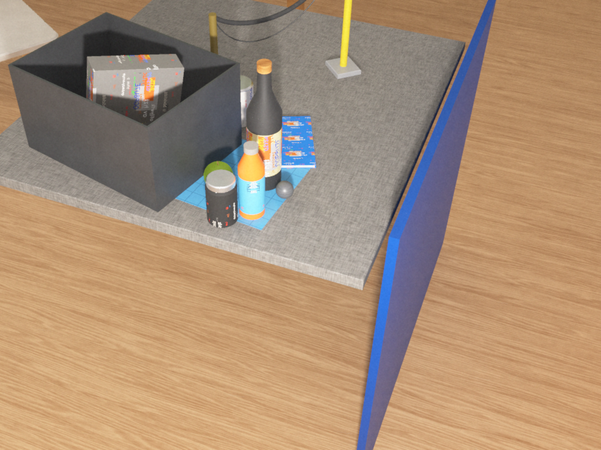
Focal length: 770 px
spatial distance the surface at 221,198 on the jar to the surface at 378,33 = 3.1 feet.
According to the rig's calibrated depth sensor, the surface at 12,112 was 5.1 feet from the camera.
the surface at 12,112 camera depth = 5.1 feet.
